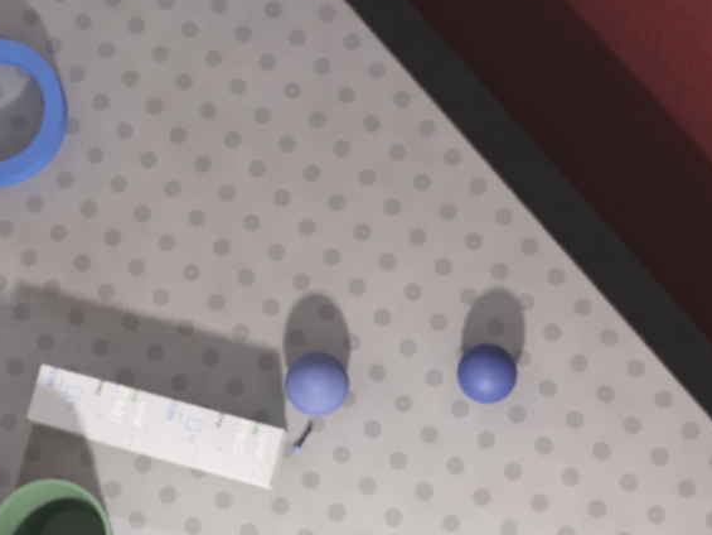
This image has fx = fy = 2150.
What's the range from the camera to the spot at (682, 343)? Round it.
2.1 m
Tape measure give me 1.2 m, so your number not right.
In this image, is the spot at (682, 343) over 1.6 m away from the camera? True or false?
false
